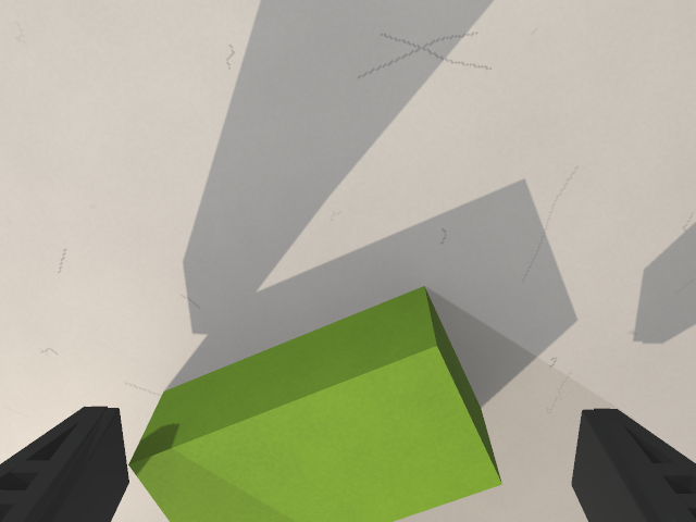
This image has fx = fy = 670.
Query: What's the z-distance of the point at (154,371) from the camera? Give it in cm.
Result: Estimated at 14.8 cm.
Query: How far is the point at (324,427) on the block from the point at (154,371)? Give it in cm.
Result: Looks like 4.6 cm.
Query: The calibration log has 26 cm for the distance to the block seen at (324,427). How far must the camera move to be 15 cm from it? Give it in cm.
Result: That comes to 11 cm.
